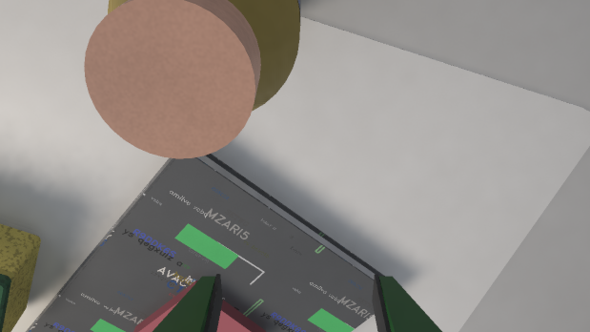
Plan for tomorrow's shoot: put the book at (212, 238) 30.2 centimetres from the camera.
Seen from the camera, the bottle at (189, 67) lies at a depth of 8.4 centimetres.
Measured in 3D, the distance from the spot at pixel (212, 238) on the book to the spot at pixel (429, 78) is 12.2 centimetres.
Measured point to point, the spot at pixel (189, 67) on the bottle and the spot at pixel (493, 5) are 14.6 centimetres apart.
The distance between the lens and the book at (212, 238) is 23.1 centimetres.
